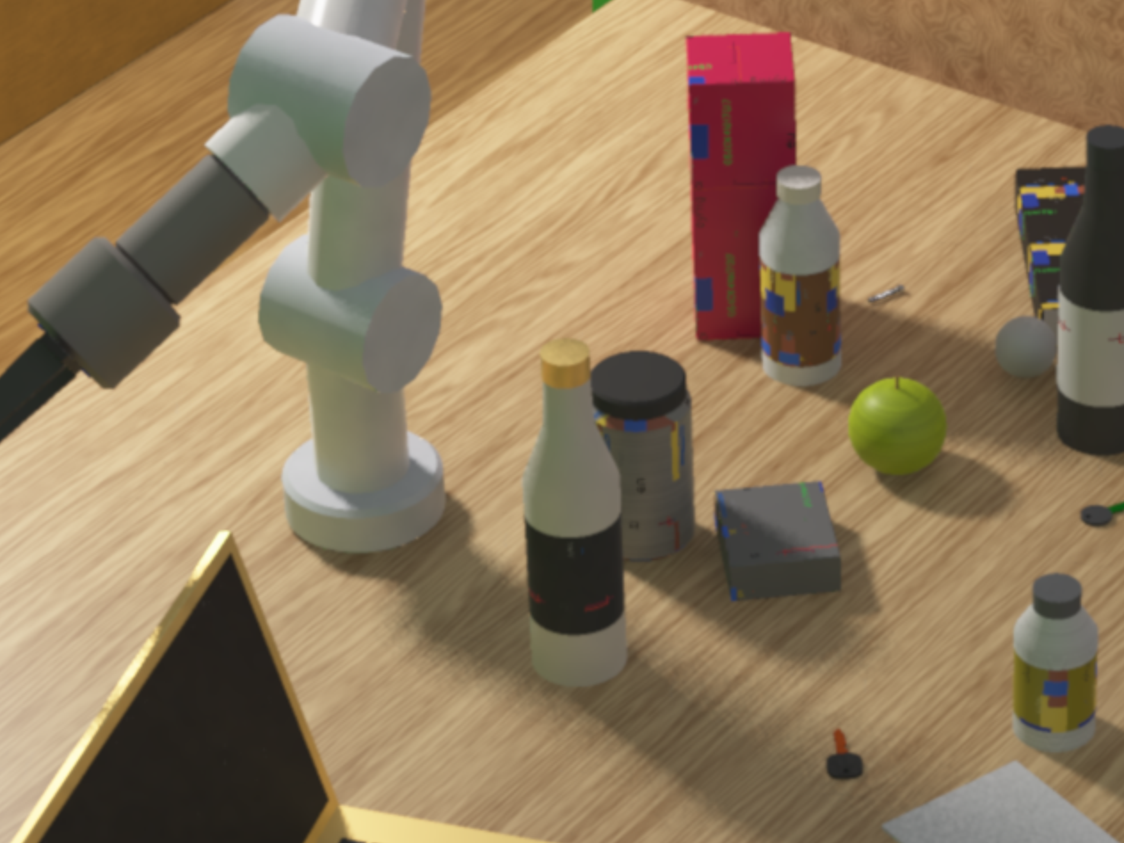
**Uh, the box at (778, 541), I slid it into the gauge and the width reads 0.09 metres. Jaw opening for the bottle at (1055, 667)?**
about 0.06 metres

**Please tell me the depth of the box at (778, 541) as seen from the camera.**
about 3.59 metres

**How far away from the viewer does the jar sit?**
about 3.57 metres

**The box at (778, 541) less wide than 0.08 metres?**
no

